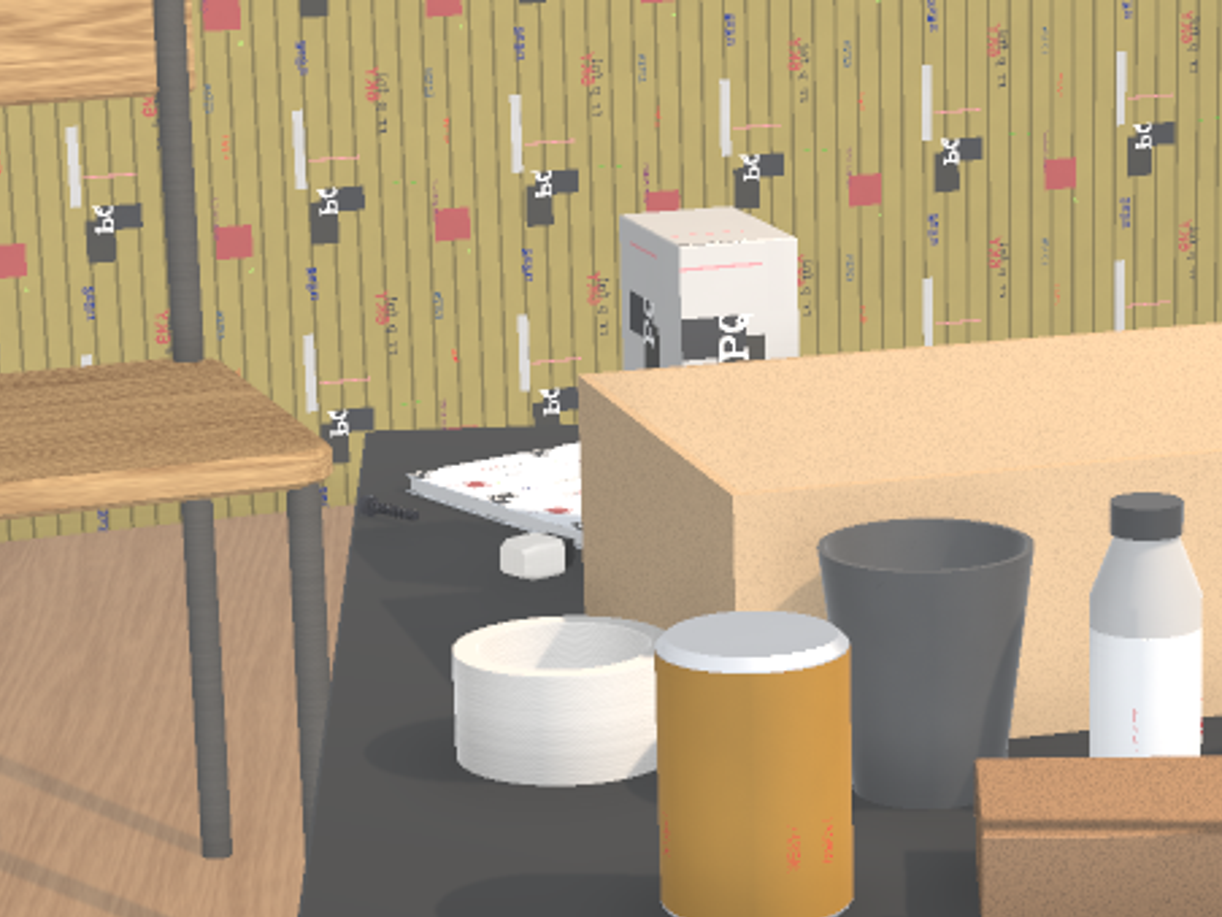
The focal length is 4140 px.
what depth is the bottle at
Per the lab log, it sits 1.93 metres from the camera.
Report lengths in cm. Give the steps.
Depth: about 193.0 cm (as stated)
Answer: 193.0 cm
